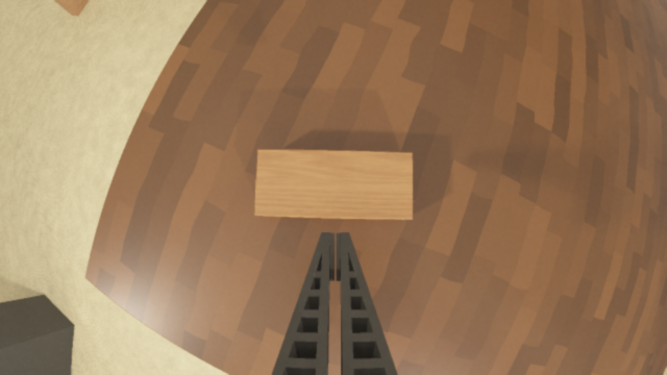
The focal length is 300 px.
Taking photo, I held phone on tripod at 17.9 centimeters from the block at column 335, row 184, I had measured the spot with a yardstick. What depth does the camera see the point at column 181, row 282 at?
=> Approximately 19.9 centimeters.
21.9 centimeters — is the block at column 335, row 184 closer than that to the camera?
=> Yes.
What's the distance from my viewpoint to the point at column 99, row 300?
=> Approximately 85.1 centimeters.
